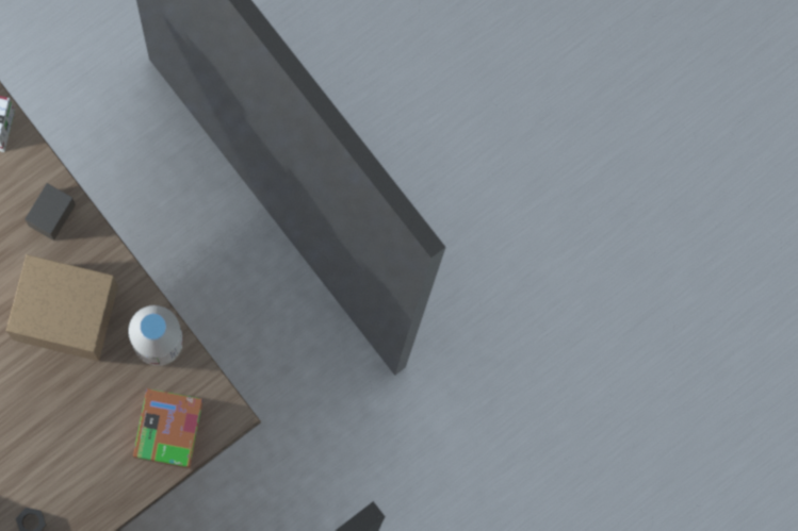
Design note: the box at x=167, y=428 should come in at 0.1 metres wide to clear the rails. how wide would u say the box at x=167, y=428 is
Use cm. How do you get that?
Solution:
Depth ≈ 347.7 cm
Edge pixels: (139, 422), (196, 434)
Apparent size = √((196 − 139)² + (434 − 422)²) = 58 px
Focal length ≈ 2910 px
Real size = depth × apparent size / focal length = 347.7 × 58 / 2910 = 6.9 cm
